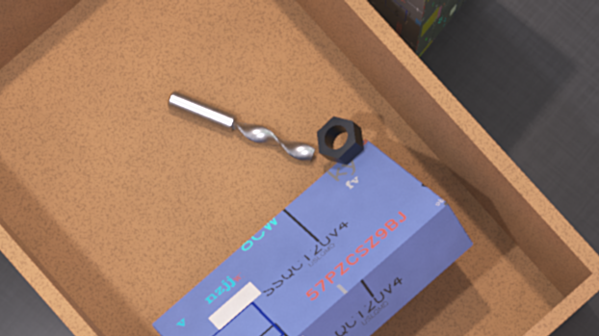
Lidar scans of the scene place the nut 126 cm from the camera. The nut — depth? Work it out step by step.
Depth = 126.0 cm, as given
So the depth is 126.0 cm.
